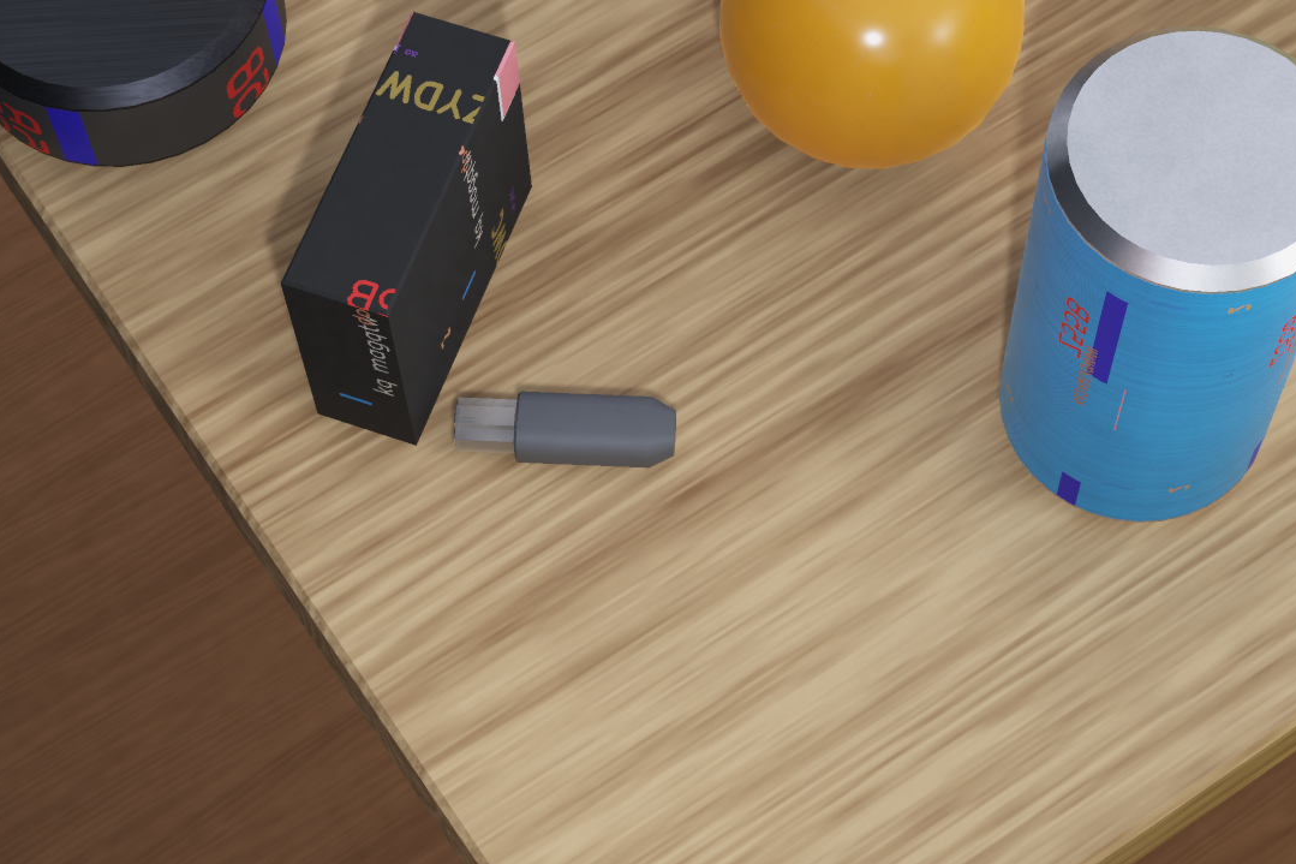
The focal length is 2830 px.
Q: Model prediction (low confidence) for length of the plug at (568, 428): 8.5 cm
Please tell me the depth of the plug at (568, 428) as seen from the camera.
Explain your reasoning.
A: Actual size ~ 5.4 cm
Opposite edges: (454, 424), (675, 433)
Size in the image = sqrt((675 - 454)**2 + (433 - 424)**2) = 221 px
Distance from the camera = focal length * actual size / size in the image = 2830 * 5.4 / 221 = 69.1 cm
